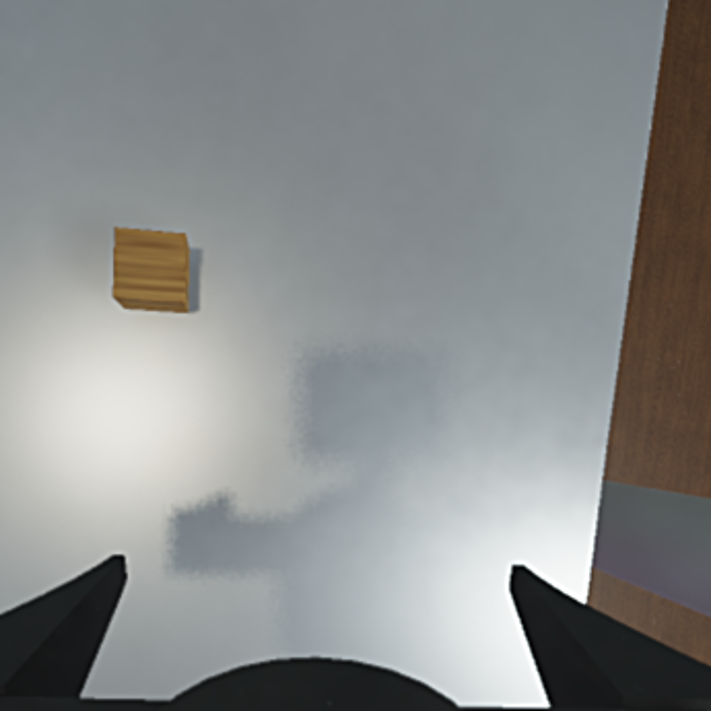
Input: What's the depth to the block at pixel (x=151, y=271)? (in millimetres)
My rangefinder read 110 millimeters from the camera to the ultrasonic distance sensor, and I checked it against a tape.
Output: 241 millimeters
